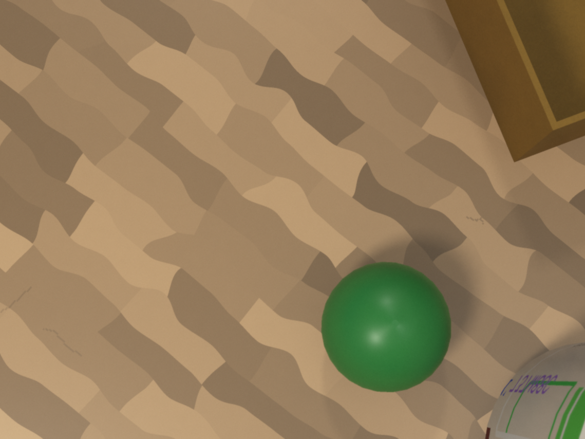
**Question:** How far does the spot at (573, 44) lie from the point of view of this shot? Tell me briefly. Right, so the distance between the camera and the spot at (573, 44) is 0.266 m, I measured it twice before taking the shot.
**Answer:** The camera is 0.266 m from the spot at (573, 44).

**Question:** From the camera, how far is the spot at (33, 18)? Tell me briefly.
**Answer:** It's 0.264 m away.

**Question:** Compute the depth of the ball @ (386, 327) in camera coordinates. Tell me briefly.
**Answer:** 0.223 m.

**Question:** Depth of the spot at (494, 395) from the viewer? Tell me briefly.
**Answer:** It's 0.253 m away.

